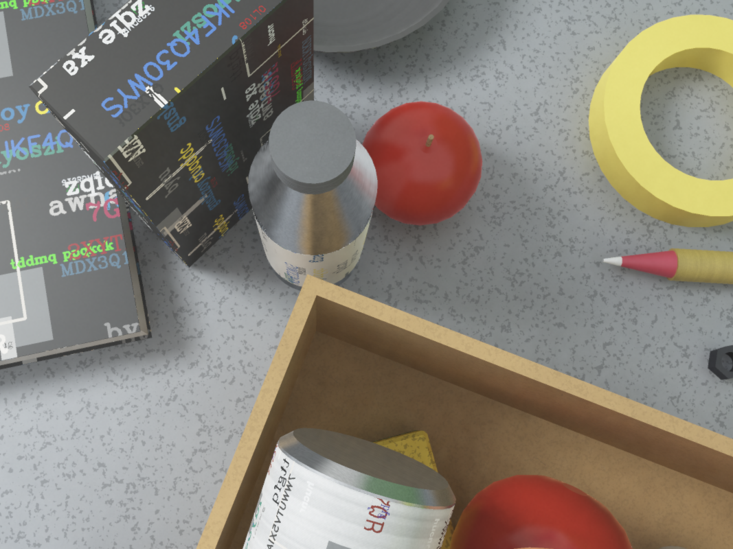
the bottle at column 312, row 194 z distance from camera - 285 millimetres
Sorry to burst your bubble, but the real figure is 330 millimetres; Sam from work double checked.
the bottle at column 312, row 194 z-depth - 330 millimetres
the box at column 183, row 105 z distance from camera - 305 millimetres
